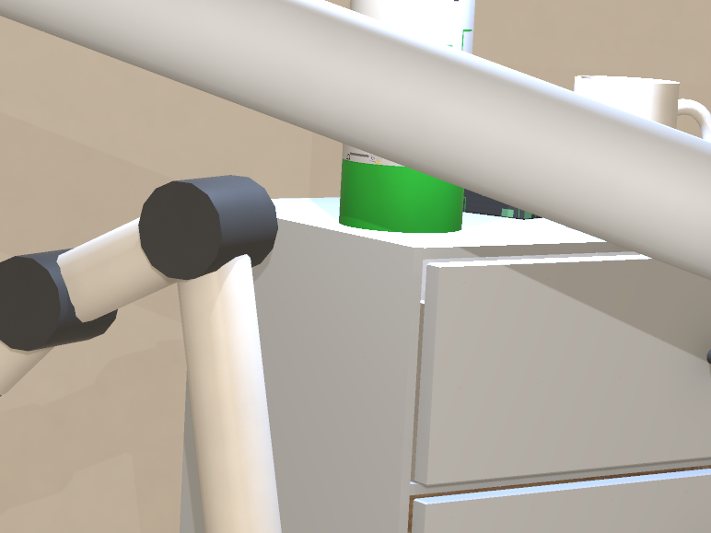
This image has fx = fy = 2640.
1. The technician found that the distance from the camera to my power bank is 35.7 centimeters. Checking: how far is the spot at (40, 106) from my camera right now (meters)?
4.47 metres
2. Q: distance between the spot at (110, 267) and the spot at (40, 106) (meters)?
2.97 metres
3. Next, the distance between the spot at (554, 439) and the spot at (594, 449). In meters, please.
0.03 metres
